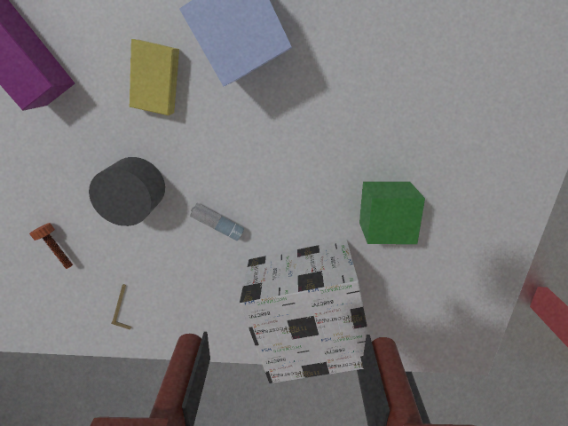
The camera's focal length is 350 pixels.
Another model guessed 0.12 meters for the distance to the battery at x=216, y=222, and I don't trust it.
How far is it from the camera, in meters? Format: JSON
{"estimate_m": 0.322}
